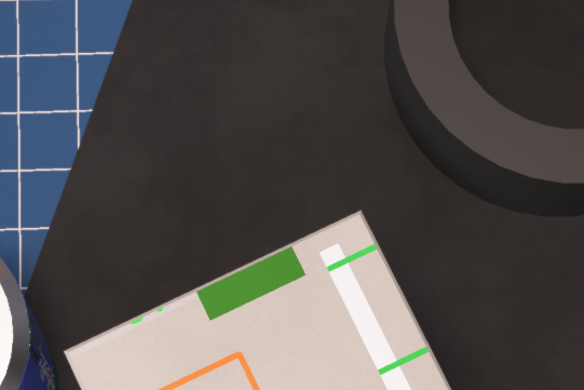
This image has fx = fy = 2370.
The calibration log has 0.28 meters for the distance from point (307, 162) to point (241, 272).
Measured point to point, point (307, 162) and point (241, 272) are 0.28 meters apart.
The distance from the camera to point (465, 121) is 0.89 meters.
